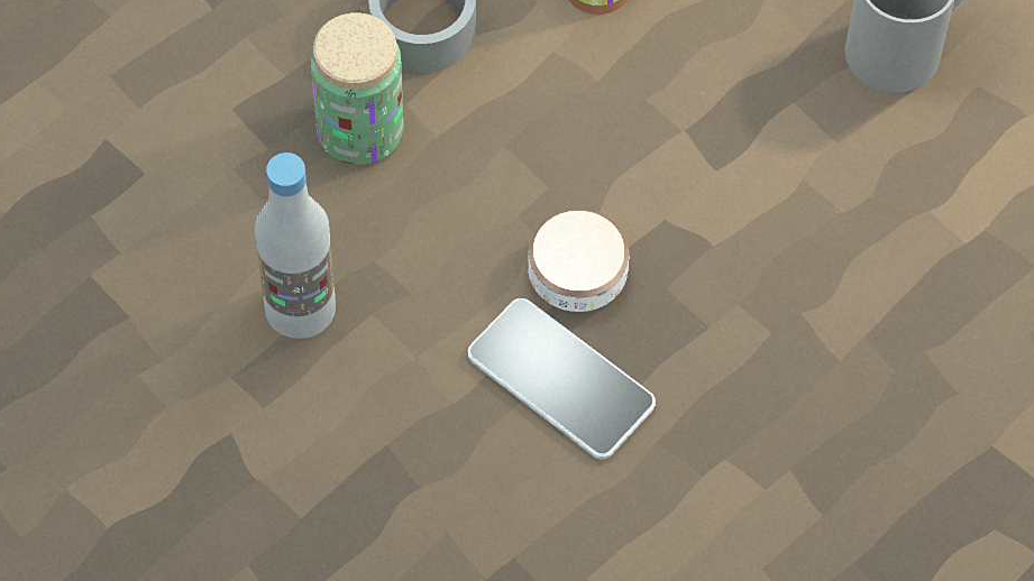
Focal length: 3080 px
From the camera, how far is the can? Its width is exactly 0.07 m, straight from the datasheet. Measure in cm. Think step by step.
Actual size ≈ 7.0 cm, as given
Opposite edges: (528, 260), (628, 260)
Apparent size = 628 − 528 = 100 px
Distance = focal length × actual size / apparent size = 3080 × 7.0 / 100 = 215.6 cm
